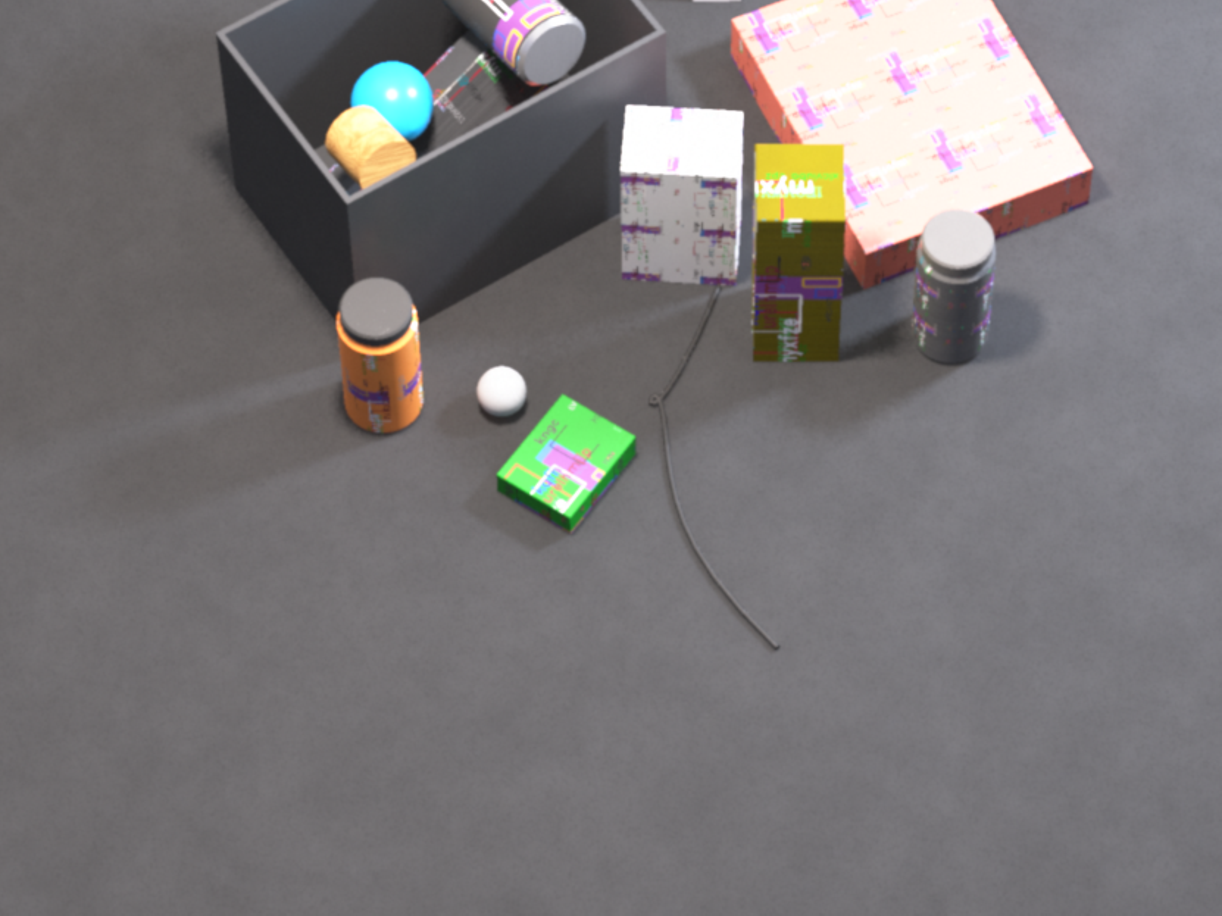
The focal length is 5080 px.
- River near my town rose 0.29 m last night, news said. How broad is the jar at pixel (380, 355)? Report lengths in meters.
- 0.06 m
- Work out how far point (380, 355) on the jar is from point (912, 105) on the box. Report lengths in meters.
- 0.52 m
